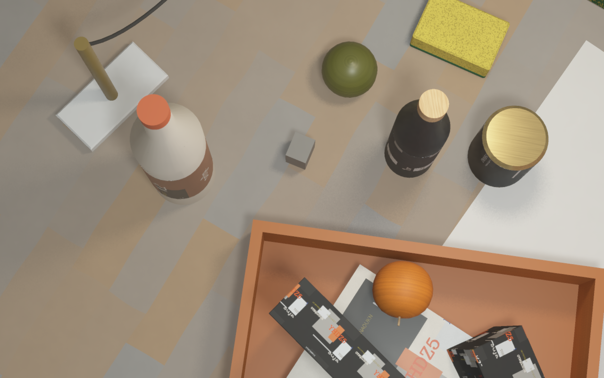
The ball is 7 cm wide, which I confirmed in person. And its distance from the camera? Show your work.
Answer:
Actual size ≈ 7.0 cm (given)
Edge pixels: (322, 69), (377, 69)
Size in the image = 377 - 322 = 55 px
Focal length ≈ 1090 px
Distance = focal length · actual size / size in the image = 1090 · 7.0 / 55 = 138.7 cm
